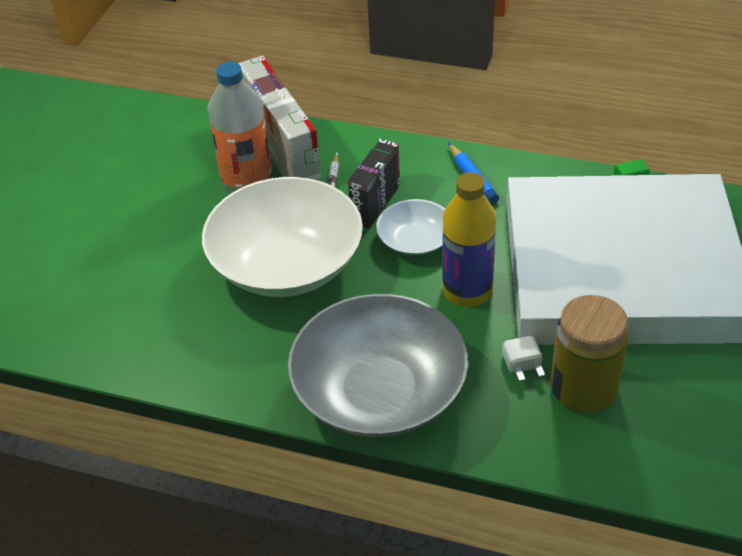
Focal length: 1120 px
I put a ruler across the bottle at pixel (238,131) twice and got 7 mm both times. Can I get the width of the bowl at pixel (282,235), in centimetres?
18 centimetres
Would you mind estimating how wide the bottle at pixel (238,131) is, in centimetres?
About 7 centimetres, going by the photo. Is 7 mm a typo?
